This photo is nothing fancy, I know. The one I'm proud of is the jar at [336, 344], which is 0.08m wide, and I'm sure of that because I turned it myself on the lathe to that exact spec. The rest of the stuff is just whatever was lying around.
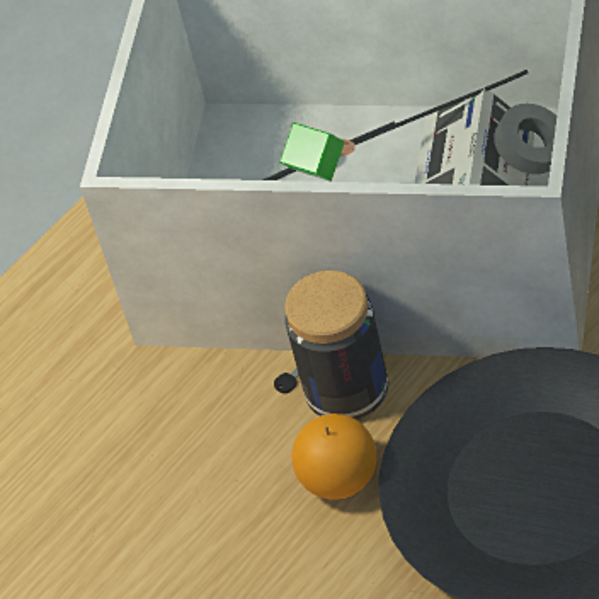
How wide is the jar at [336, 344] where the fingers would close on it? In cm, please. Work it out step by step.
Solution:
Real span = 8.0 cm (as stated)
There's nothing to calculate: the width is 8.0 cm.
